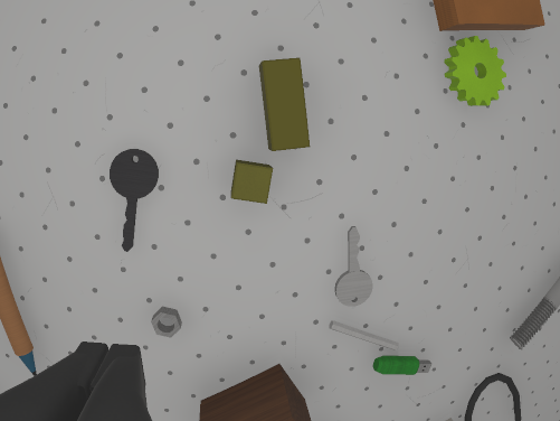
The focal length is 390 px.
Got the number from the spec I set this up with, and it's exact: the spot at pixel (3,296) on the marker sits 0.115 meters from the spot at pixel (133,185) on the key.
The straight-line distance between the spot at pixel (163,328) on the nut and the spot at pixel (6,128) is 0.157 meters.
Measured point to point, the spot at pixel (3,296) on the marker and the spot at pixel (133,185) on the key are 0.115 meters apart.
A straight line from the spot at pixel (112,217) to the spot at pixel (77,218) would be 0.022 meters long.
